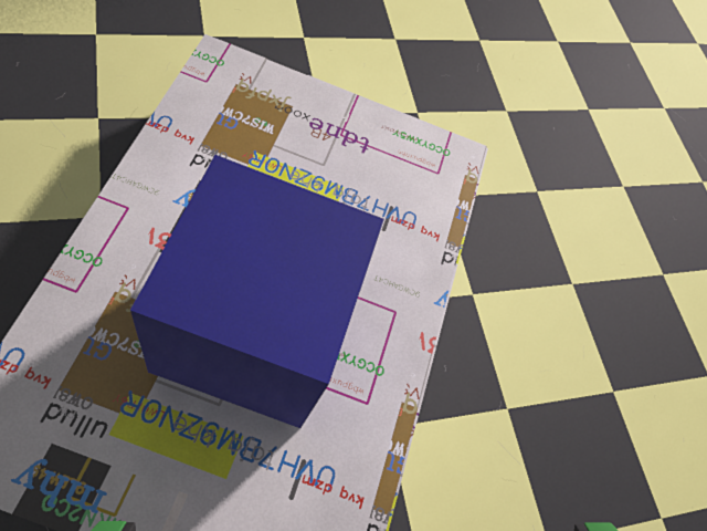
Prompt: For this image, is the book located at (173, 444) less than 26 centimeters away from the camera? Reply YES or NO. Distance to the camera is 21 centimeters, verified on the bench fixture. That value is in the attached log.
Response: YES

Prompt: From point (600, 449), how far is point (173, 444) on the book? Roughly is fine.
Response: Straight line: 19 centimeters.

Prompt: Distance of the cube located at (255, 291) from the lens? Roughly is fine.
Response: That's 18 centimeters.

